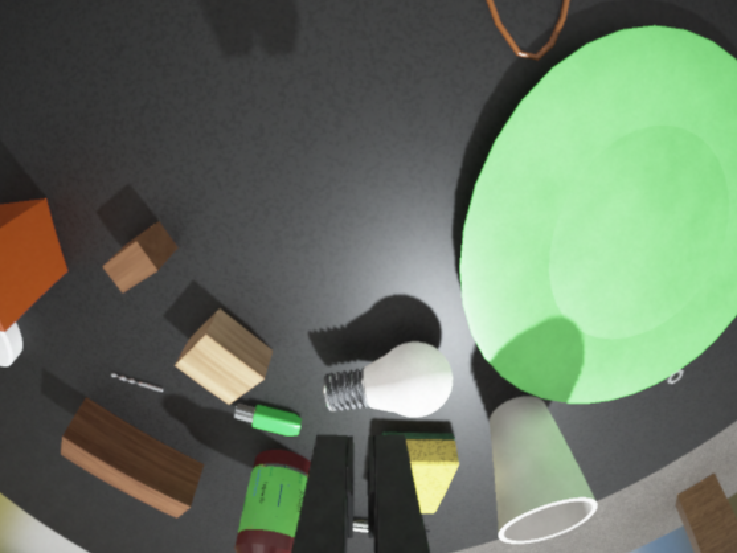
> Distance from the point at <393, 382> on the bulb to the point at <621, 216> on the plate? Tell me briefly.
Roughly 6.5 in.
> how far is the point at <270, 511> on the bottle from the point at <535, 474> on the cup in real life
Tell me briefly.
roughly 7.8 in
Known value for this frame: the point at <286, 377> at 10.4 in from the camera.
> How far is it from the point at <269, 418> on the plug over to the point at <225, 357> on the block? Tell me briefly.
3.1 in
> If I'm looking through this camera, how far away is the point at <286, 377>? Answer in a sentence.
The camera is 10.4 in from the point at <286, 377>.
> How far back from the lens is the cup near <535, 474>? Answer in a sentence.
That's 8.2 in.
